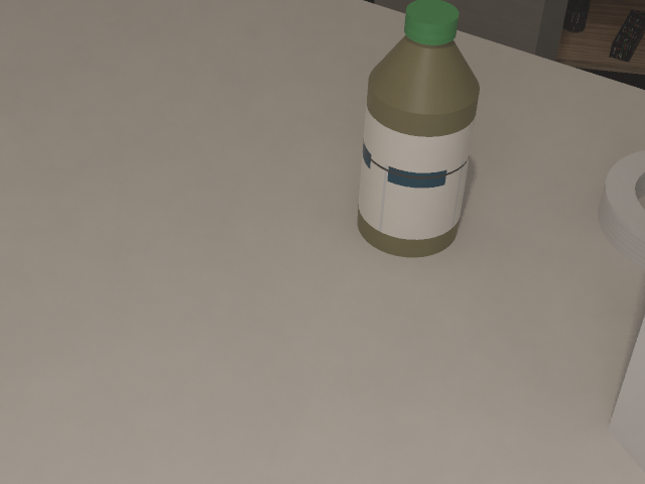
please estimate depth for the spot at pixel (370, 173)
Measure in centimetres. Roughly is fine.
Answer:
67 centimetres
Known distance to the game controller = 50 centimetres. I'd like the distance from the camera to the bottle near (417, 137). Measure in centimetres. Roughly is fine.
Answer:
63 centimetres
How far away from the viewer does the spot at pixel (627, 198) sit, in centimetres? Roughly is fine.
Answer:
71 centimetres
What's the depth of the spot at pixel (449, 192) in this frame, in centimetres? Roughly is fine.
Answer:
66 centimetres
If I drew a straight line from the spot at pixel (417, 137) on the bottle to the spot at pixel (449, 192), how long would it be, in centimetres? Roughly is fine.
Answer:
5 centimetres
